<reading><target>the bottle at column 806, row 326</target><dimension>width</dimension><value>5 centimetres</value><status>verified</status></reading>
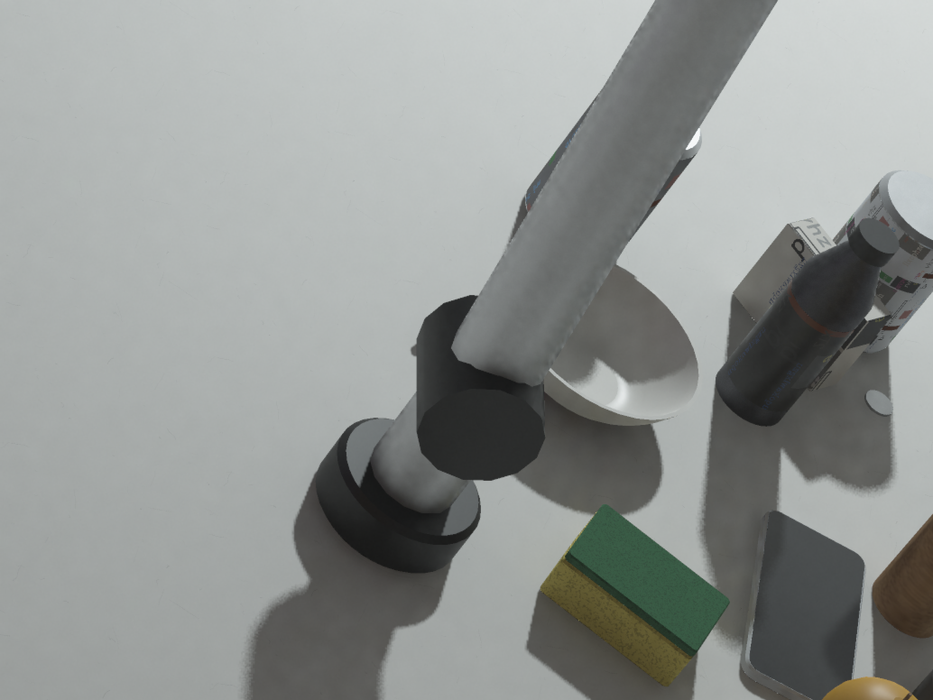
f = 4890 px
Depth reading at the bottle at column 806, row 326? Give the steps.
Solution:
True size: about 5.0 cm (as stated)
Endpoints: (779, 294), (842, 344)
Apparent size = sqrt((842 - 779)^2 + (344 - 294)^2) = 80 px
Depth = focal length * true size / apparent size = 4890 * 5.0 / 80 = 305.6 cm
